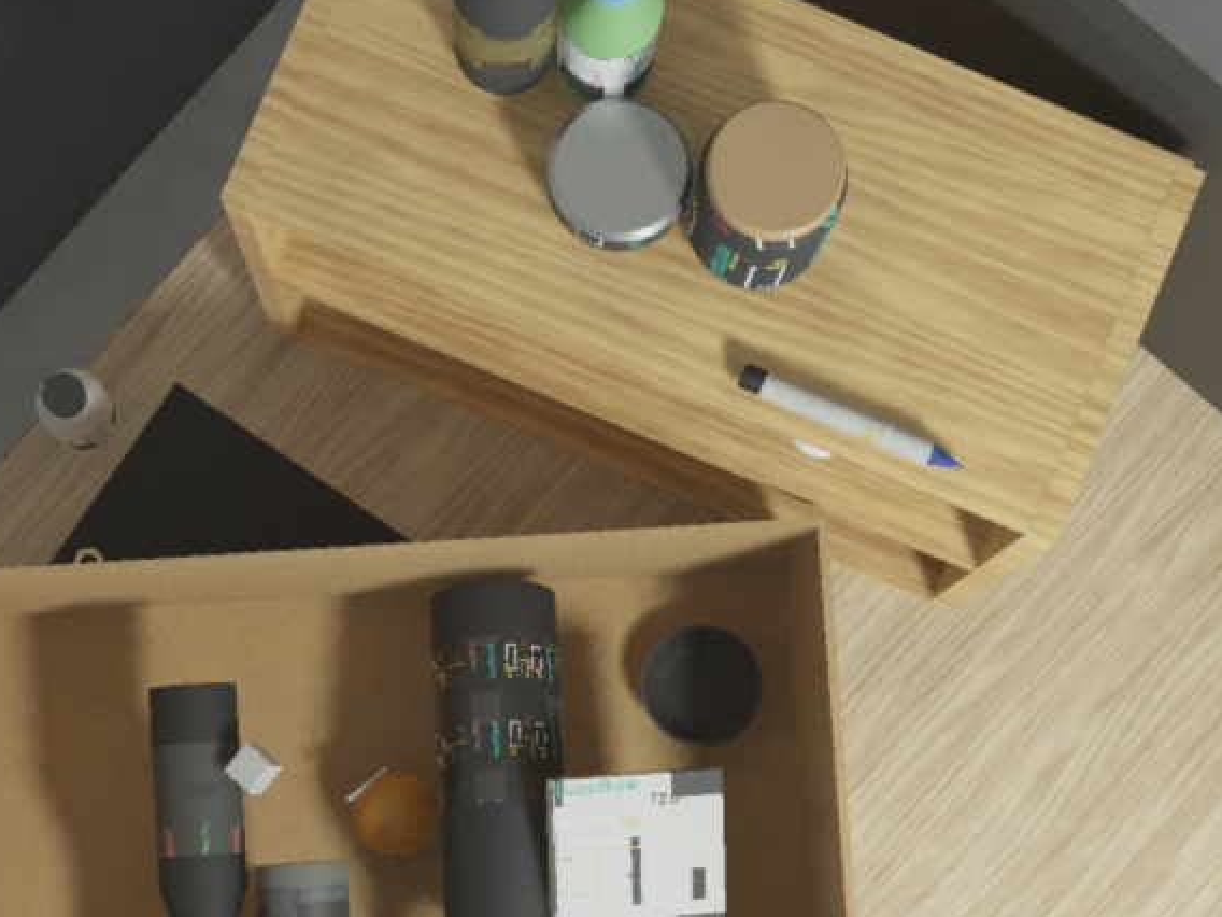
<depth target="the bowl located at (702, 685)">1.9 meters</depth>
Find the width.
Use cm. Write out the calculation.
Distance ≈ 190.0 cm, as given
Opposite edges: (642, 685), (762, 685)
Apparent size = 762 − 642 = 120 px
Focal length ≈ 2870 px
Real size = distance × apparent size / focal length = 190.0 × 120 / 2870 = 7.9 cm
